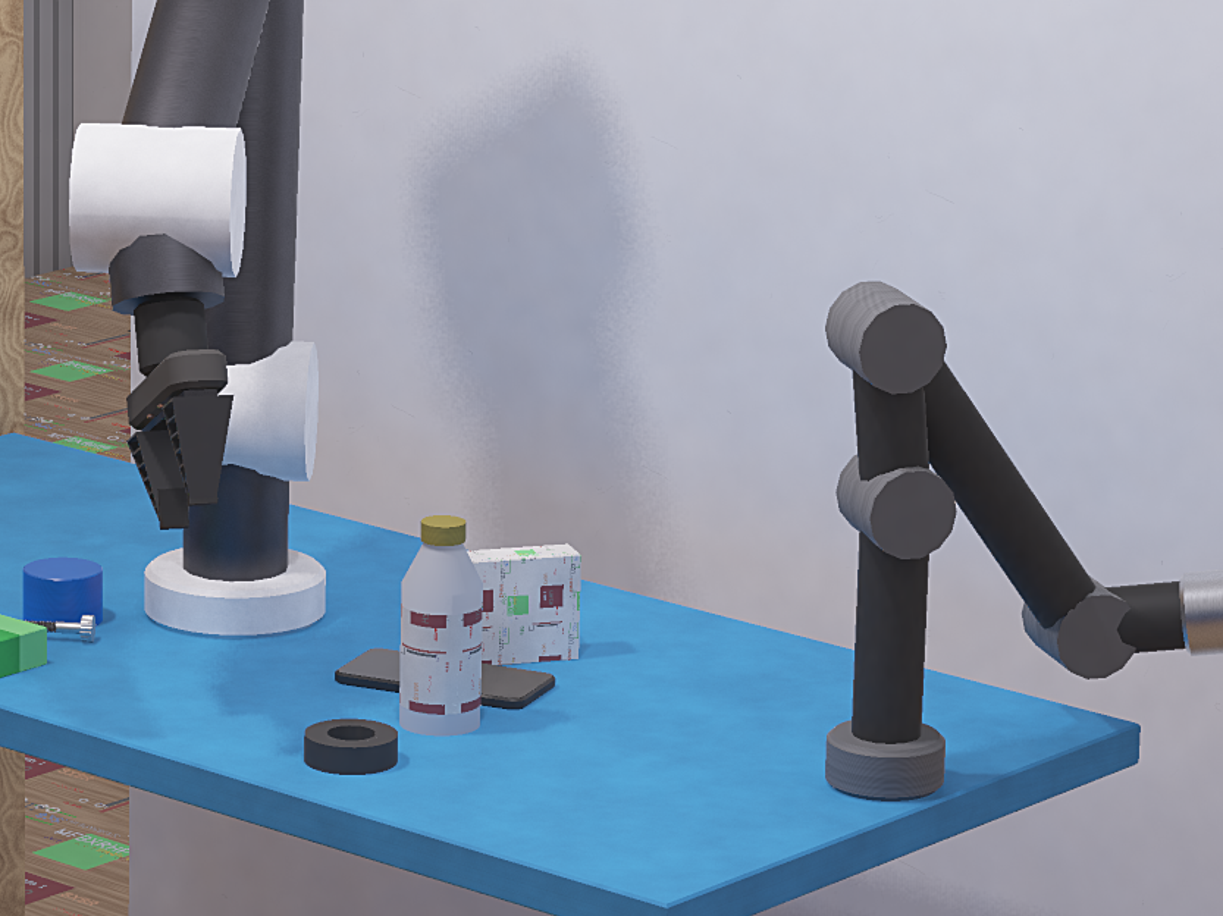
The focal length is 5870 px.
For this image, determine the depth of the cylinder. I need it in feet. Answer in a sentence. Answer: It's roughly 13.5 feet from the lens.
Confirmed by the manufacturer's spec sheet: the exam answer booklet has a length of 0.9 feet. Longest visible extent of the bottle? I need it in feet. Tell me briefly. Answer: About 0.5 feet.
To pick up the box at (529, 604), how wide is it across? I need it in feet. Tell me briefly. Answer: roughly 0.2 feet
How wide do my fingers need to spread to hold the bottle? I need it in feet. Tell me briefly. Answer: Something like 0.2 feet.
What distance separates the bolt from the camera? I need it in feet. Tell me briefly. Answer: Approximately 13.4 feet.
